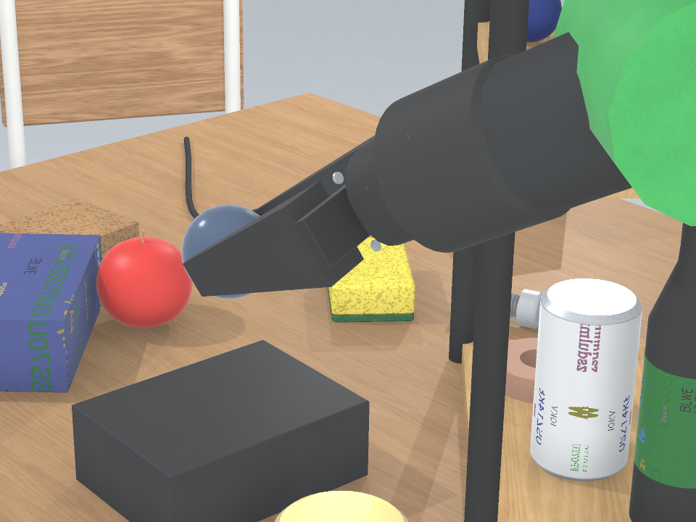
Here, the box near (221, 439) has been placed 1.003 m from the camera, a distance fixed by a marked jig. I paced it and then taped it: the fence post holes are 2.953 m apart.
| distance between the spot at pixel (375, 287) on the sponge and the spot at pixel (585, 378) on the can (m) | 0.317 |
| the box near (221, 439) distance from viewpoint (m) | 1.003 |
